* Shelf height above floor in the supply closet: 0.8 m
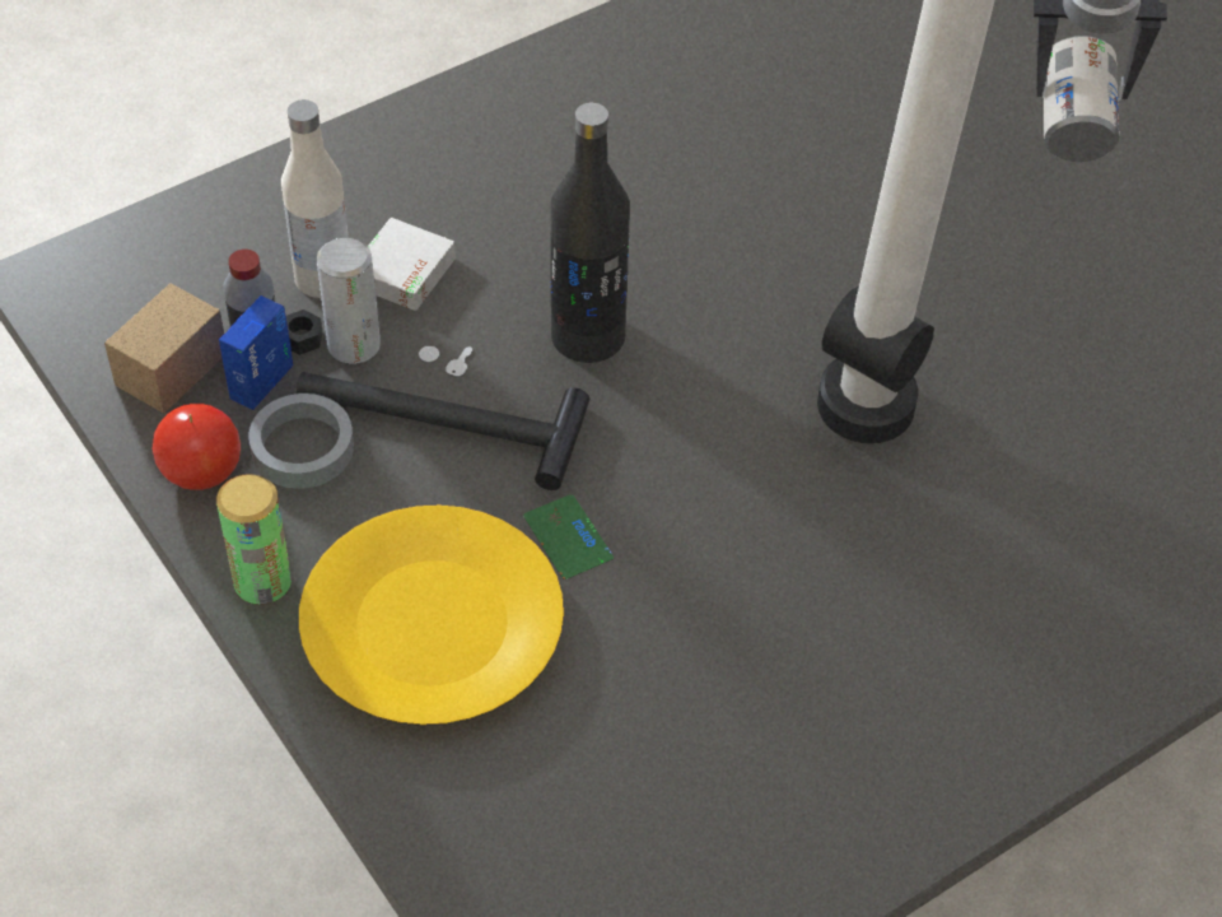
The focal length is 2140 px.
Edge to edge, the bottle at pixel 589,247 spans 0.07 m.
